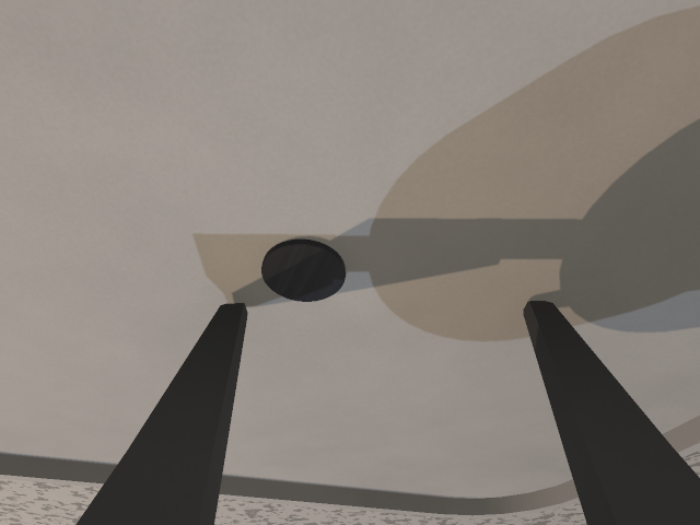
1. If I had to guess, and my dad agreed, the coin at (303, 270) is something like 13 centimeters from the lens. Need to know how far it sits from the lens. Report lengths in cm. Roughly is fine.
~10 centimeters
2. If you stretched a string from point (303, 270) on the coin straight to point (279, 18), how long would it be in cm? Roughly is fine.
~5 centimeters
